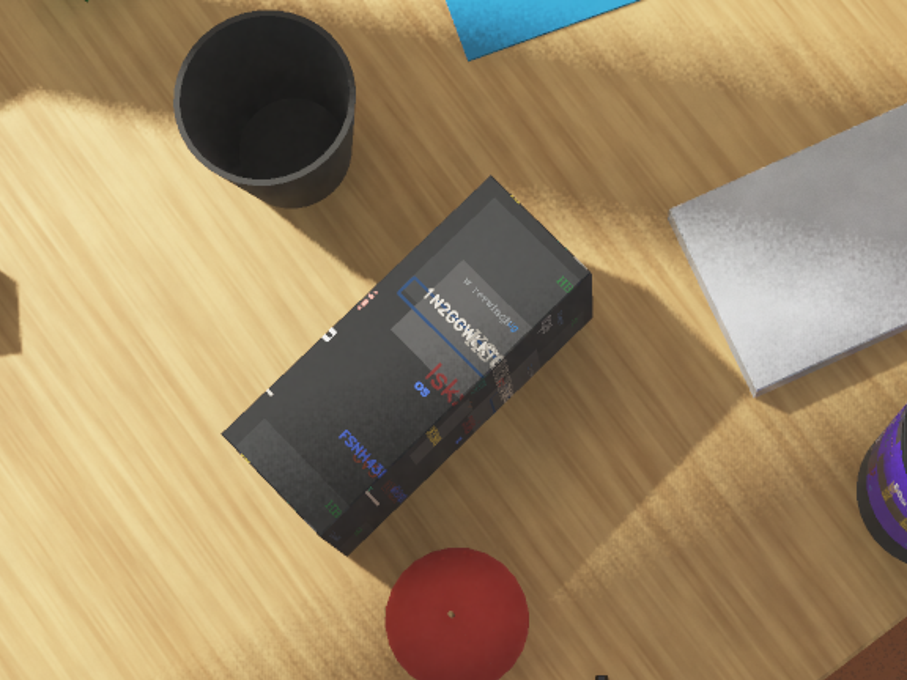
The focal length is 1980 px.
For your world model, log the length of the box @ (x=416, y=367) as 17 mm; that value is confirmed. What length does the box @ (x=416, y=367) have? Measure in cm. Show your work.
17 mm can't be right, so I'll go by the picture.
Distance from the camera ≈ 89.6 cm
Edge pixels: (282, 496), (552, 235)
Size in pixels = √((552 − 282)² + (496 − 235)²) = 376 px
Physical size = distance from the camera × size in pixels / focal length = 89.6 × 376 / 1980 = 17.0 cm
